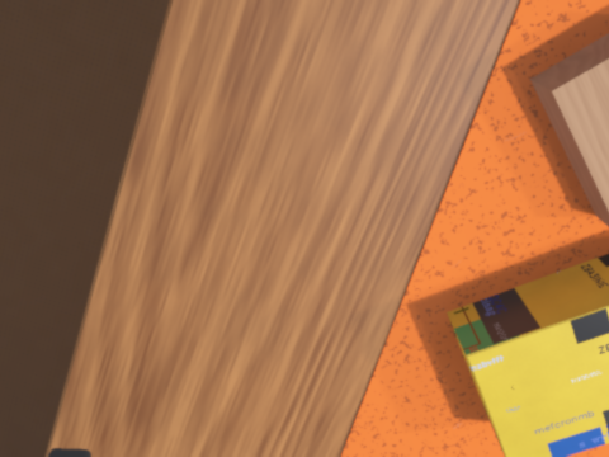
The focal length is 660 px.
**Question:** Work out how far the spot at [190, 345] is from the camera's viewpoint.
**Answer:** 398 millimetres

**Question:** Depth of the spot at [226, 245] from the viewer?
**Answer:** 373 millimetres

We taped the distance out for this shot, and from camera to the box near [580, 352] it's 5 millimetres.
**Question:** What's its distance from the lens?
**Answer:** It looks closer to 351 millimetres, so I'd double-check that 5 millimetres.

